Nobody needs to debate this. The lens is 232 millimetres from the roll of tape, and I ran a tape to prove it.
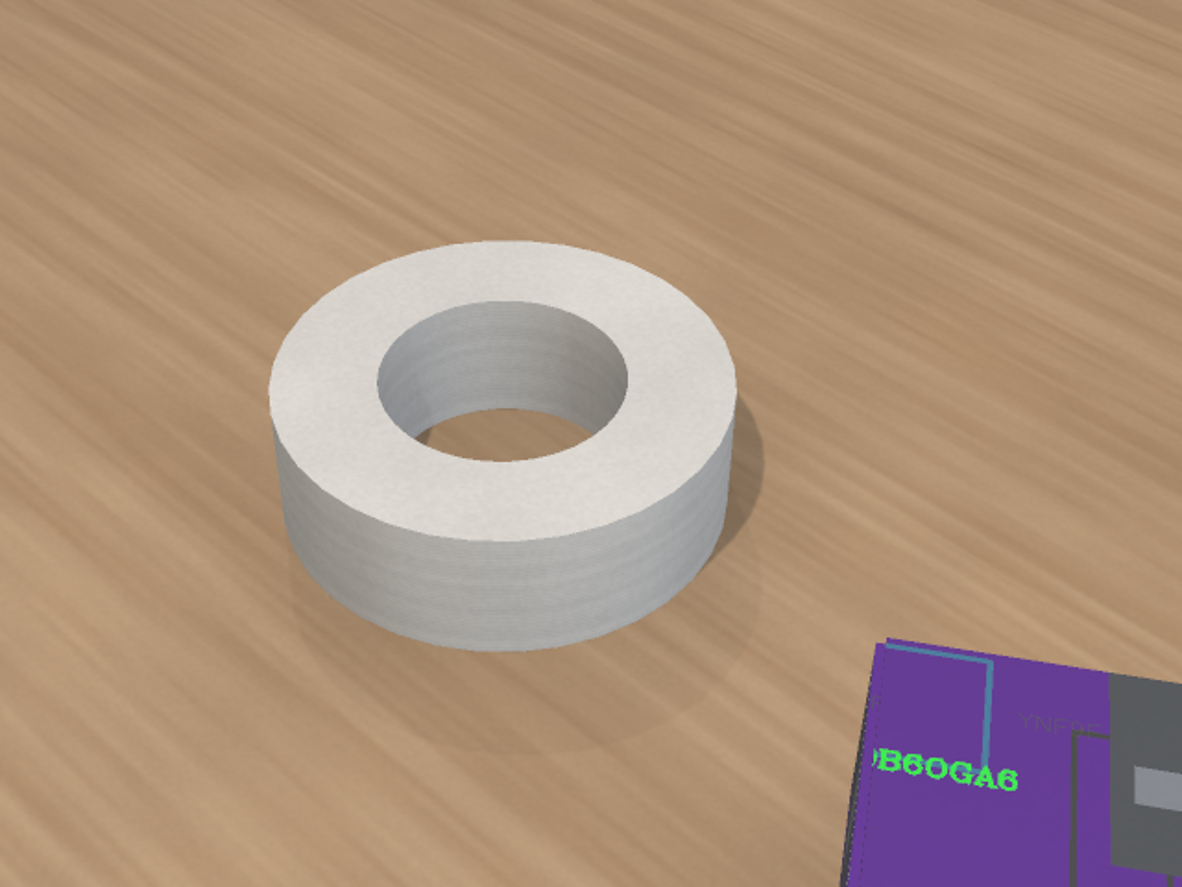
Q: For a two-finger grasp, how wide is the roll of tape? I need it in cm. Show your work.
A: Distance from the camera = 23.2 cm (your figure)
Edges: (276, 446), (730, 446)
Apparent size = 730 - 276 = 454 px
Focal length ~ 1890 px
Real size = distance from the camera * apparent size / focal length = 23.2 * 454 / 1890 = 5.6 cm
